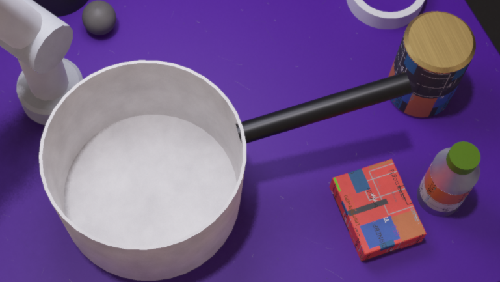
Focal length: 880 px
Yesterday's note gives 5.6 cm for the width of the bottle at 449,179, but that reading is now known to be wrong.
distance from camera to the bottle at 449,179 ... 86.5 cm
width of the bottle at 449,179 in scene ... 4.6 cm
